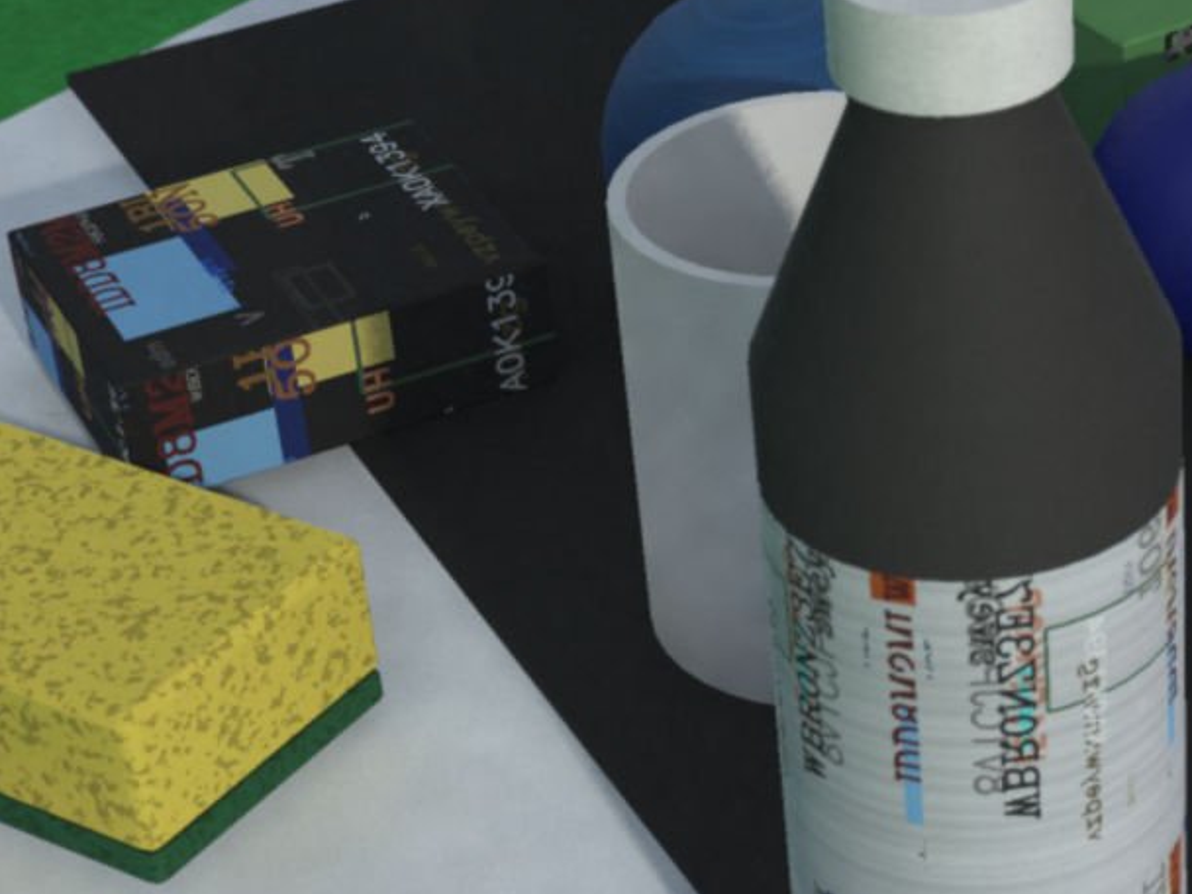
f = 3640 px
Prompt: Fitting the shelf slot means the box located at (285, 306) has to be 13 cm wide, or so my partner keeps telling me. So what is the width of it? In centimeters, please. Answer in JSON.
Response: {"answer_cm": 10}

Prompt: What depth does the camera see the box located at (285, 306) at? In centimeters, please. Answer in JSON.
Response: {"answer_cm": 68}

